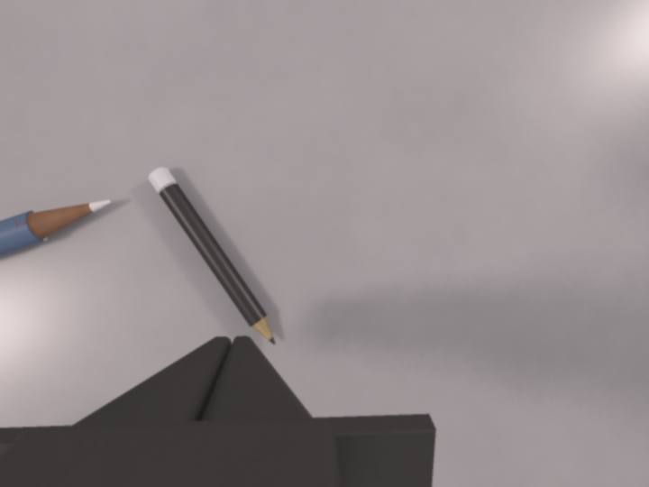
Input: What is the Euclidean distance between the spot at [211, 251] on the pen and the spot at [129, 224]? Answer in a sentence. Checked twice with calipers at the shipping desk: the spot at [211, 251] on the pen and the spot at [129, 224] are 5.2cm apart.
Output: It comes to 5.2cm.
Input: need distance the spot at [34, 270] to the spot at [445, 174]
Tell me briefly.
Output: 24cm
